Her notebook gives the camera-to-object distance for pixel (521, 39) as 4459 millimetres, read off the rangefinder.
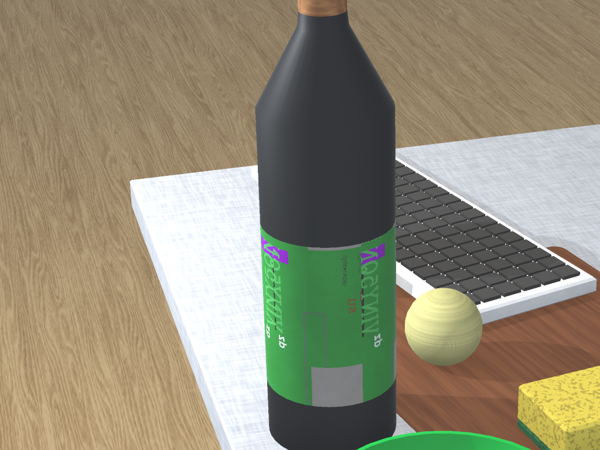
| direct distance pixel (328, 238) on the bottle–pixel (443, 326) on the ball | 177 millimetres |
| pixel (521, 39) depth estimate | 4459 millimetres |
